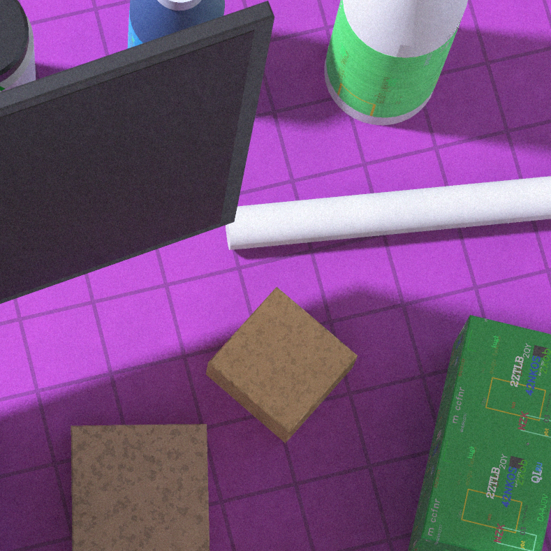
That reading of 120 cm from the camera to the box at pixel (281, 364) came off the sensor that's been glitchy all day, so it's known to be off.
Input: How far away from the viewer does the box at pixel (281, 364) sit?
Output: 157 cm.
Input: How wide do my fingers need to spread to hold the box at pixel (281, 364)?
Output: 6 cm.
